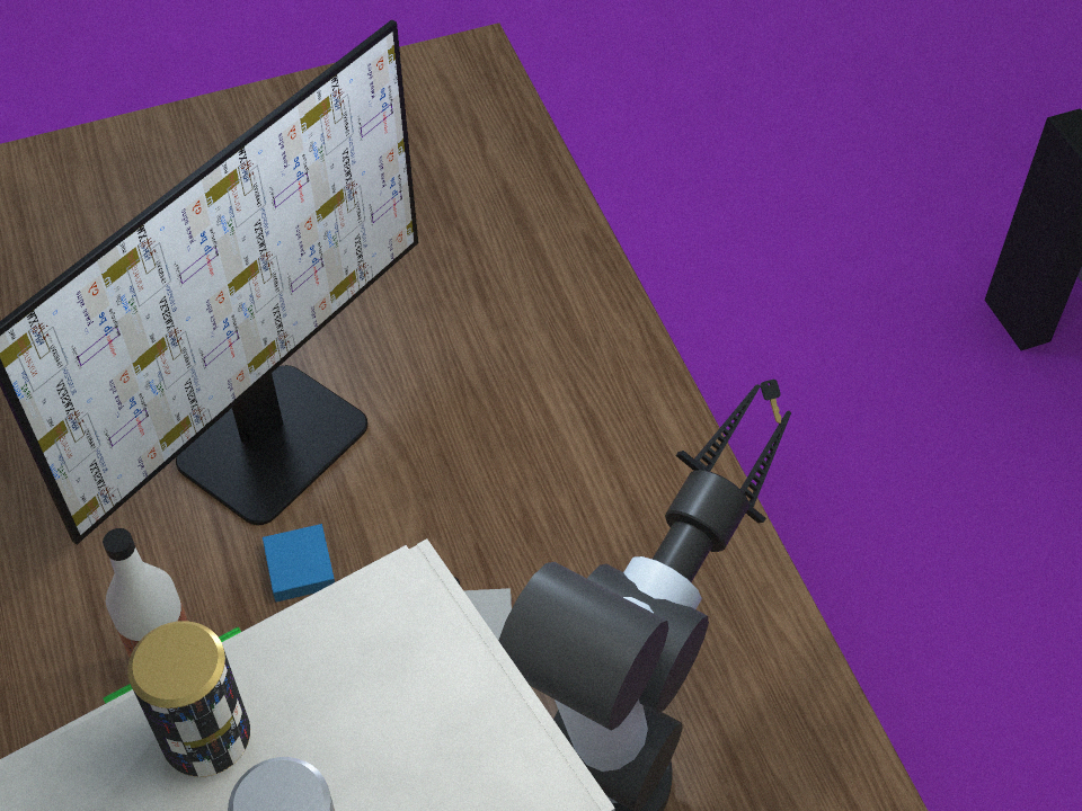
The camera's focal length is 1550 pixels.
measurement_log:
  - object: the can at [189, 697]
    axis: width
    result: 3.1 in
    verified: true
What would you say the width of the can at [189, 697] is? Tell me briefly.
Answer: According to the information above, 3.1 in.
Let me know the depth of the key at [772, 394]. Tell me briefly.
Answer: 81.3 in.
